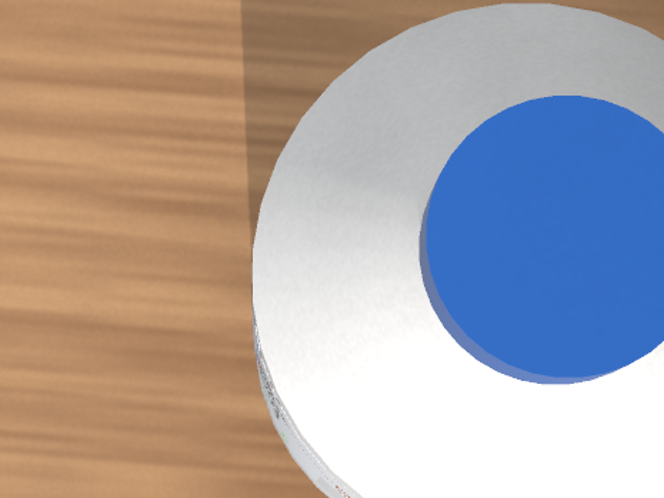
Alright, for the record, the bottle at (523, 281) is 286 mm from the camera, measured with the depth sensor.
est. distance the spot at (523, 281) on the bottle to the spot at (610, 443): 35 mm.
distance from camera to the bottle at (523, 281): 286 mm.
